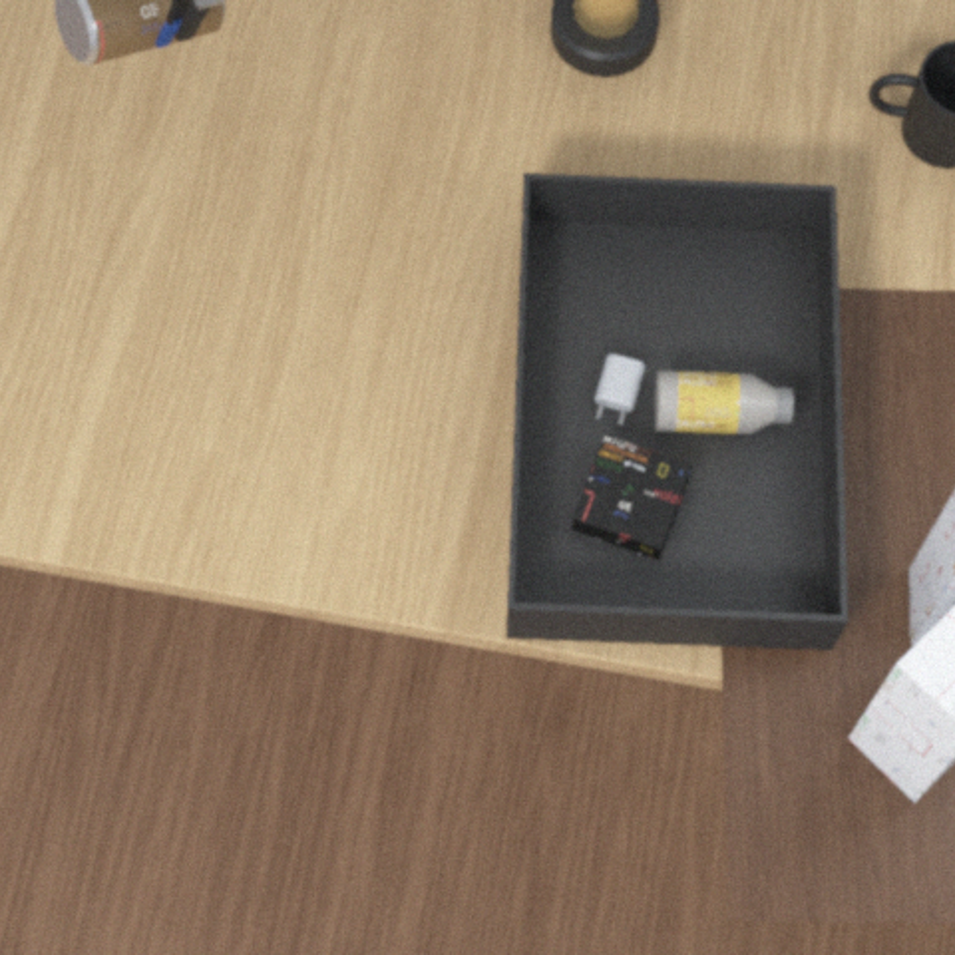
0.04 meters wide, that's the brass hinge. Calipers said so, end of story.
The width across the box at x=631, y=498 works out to 0.07 meters.
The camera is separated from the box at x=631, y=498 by 1.66 meters.
